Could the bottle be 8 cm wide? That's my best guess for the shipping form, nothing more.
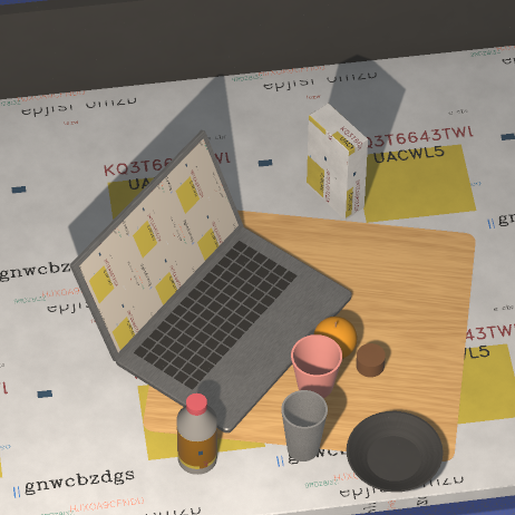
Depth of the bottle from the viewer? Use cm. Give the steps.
Real span ≈ 5.6 cm
Opposite edges: (177, 434), (216, 434)
Span in the image = 216 - 177 = 39 px
Focal length ≈ 3120 px
Depth = focal length · real span / span in the image = 3120 · 5.6 / 39 = 448.0 cm
